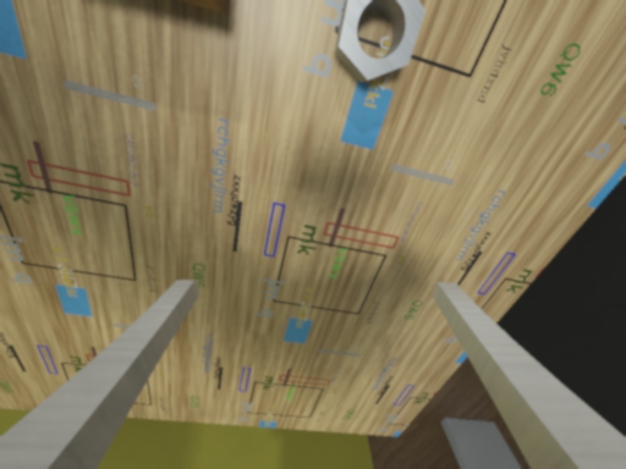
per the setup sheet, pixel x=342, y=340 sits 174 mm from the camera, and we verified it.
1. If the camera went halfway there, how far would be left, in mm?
87 mm
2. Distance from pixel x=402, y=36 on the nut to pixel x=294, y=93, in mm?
42 mm
